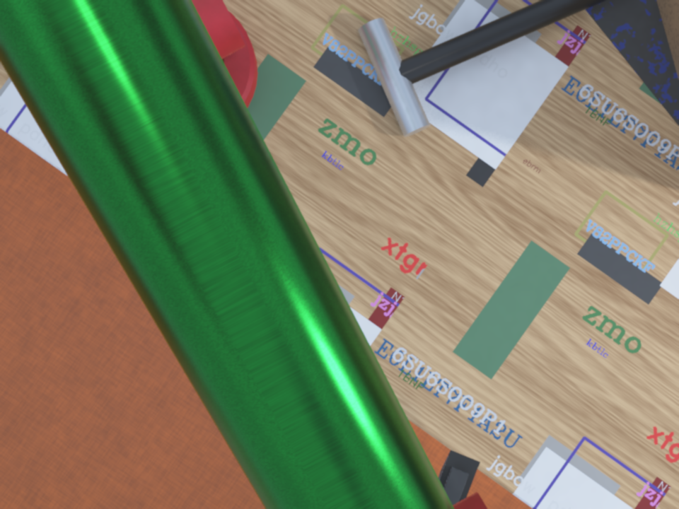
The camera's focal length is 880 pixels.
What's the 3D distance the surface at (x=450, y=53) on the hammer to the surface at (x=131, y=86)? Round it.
Approx. 0.55 metres

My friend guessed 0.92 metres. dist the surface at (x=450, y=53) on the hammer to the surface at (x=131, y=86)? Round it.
Approx. 0.55 metres

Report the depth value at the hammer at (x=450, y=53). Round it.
Approx. 0.82 metres

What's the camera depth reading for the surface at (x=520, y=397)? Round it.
Approx. 0.84 metres

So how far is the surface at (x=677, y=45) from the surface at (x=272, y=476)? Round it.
Approx. 0.65 metres

